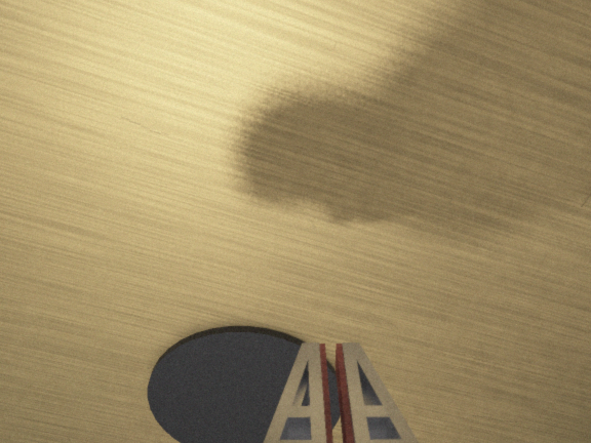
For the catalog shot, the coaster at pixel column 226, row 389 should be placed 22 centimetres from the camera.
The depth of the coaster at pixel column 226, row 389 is 24.6 centimetres.
